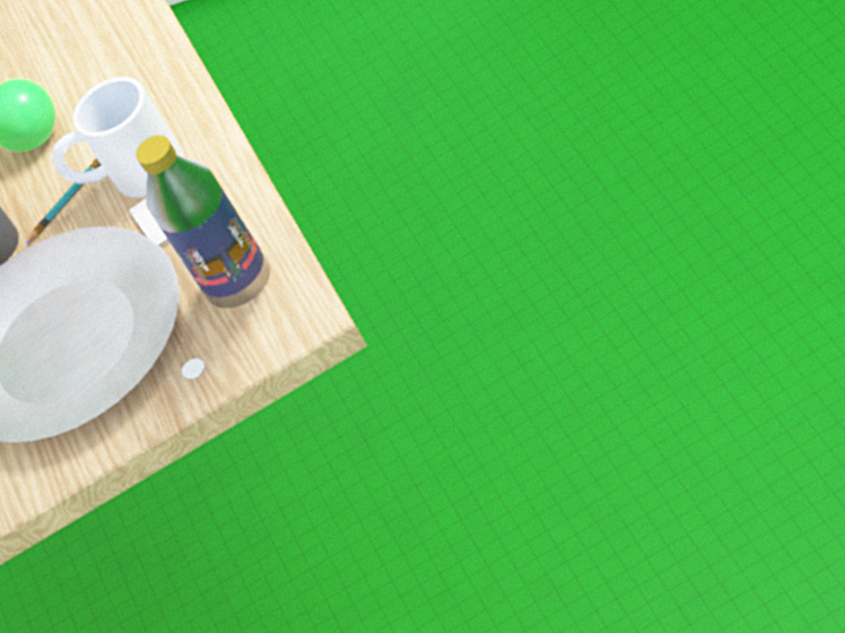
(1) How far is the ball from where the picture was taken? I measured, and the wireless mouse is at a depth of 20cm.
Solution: 235cm.
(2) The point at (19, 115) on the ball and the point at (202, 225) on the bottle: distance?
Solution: 32cm.
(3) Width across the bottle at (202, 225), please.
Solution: 6cm.
